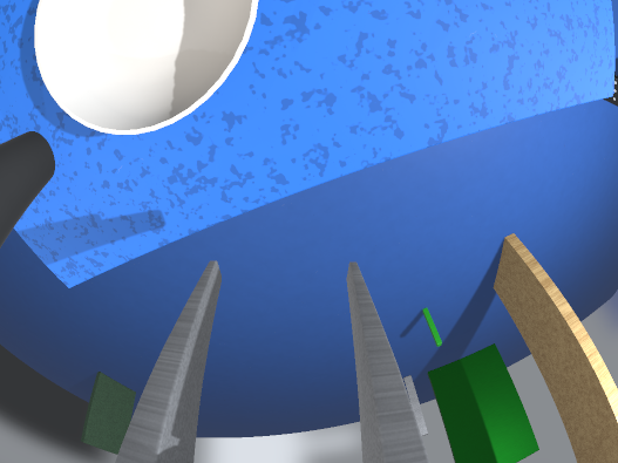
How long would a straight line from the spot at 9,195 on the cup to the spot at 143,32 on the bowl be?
0.137 meters
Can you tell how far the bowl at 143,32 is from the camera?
0.115 meters
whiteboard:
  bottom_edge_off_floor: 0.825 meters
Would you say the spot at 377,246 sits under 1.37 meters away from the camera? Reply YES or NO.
YES
